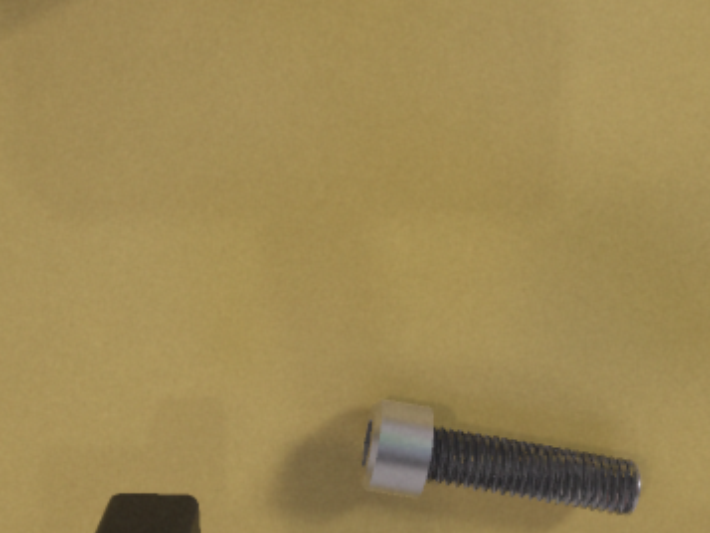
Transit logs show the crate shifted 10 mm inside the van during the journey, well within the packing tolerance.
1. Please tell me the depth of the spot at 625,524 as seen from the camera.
140 mm
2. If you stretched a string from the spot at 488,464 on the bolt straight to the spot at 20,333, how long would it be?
66 mm
